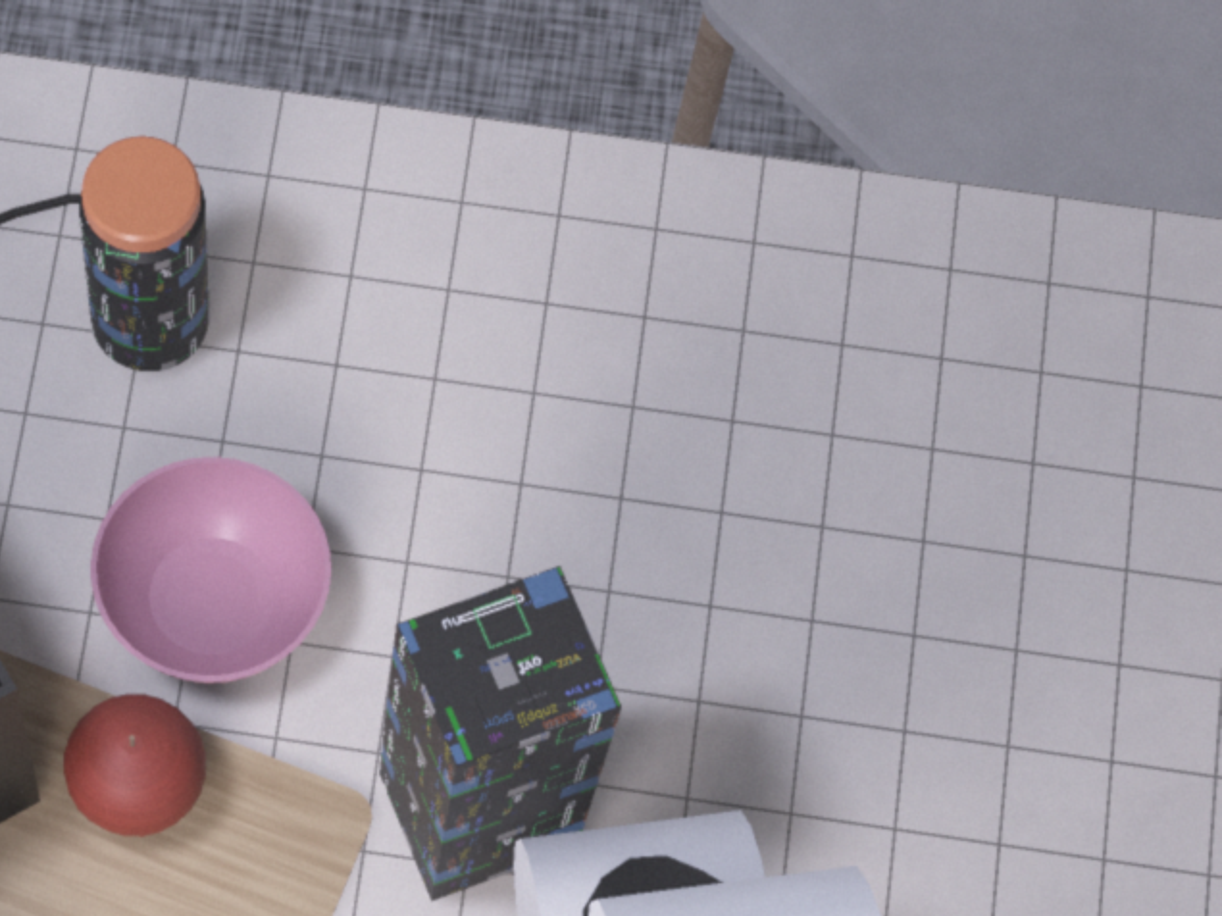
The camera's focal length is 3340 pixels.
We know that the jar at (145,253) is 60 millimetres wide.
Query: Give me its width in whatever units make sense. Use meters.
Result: 0.06 m
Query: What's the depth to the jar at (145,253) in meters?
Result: approx. 1.61 m
